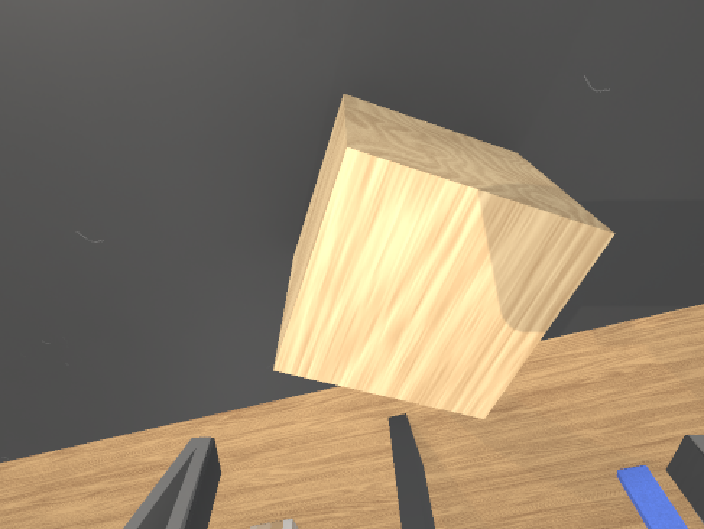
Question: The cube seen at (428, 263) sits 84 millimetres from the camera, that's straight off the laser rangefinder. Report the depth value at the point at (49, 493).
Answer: Depth: 1454 millimetres.

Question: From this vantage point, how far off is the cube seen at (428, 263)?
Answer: That's 84 millimetres.

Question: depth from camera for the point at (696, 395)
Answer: Depth: 1290 millimetres.

